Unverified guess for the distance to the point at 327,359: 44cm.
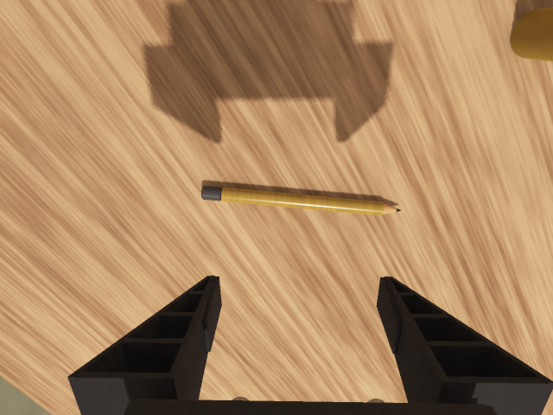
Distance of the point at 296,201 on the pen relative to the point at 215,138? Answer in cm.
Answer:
6.4cm
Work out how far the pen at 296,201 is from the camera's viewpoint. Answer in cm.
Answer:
22.7cm
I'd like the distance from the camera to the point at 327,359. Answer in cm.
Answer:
30.2cm
